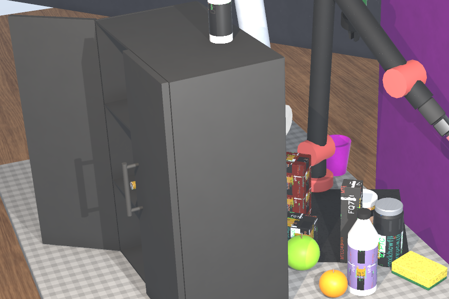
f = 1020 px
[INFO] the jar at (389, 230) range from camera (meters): 2.3
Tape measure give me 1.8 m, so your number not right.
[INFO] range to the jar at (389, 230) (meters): 1.8
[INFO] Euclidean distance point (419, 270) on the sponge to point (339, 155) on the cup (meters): 0.4
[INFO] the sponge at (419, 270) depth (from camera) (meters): 1.8
